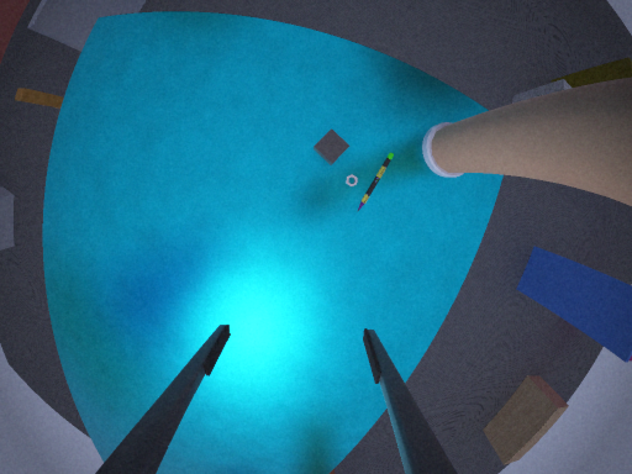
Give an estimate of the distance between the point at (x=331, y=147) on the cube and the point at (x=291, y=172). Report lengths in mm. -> 75
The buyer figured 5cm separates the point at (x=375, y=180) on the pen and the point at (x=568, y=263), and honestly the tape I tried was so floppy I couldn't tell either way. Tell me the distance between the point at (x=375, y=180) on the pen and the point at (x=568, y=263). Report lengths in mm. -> 1631
